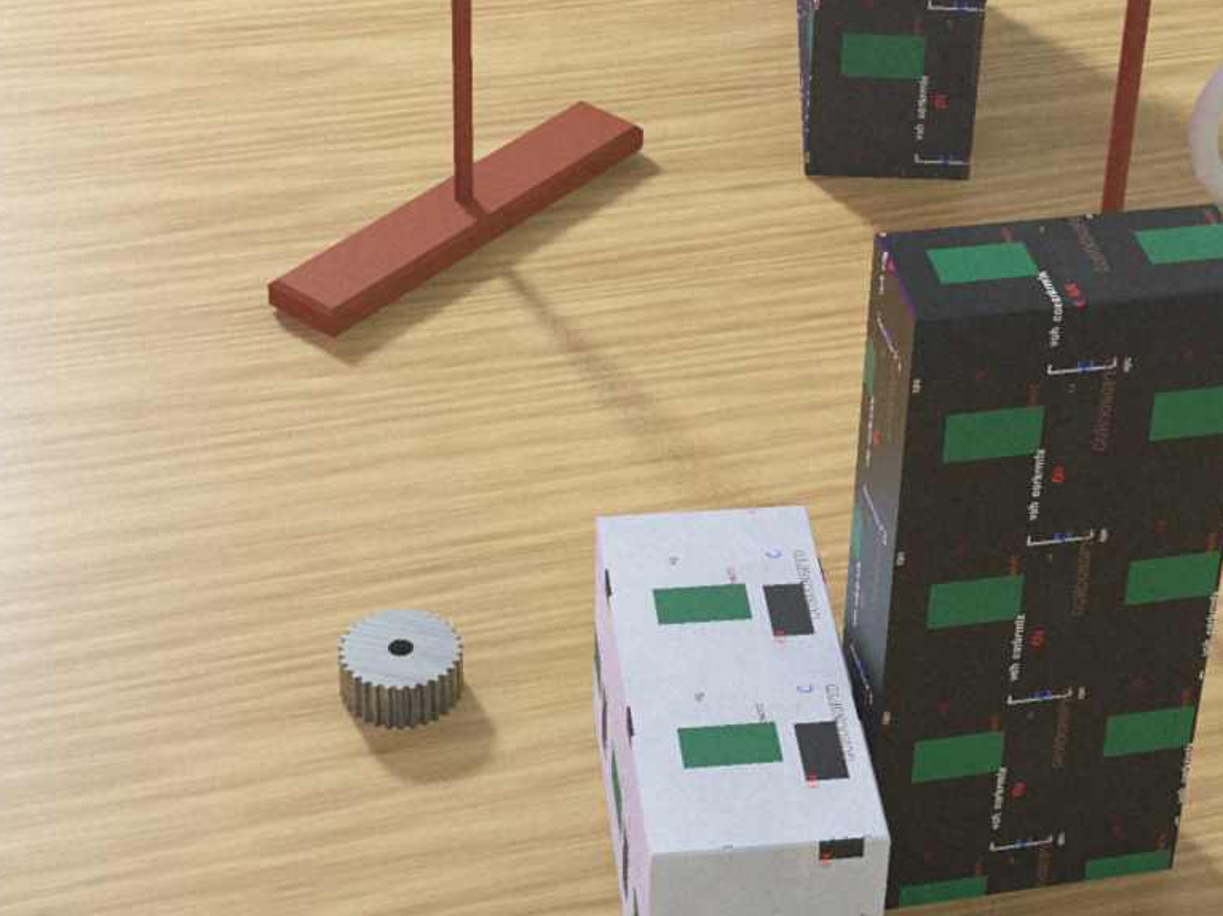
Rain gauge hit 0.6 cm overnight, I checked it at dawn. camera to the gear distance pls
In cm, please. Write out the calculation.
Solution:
Real span ≈ 3.4 cm
Endpoints: (339, 669), (462, 669)
Span in the image = 462 - 339 = 123 px
Focal length ≈ 2980 px
Depth = focal length · real span / span in the image = 2980 · 3.4 / 123 = 82.4 cm
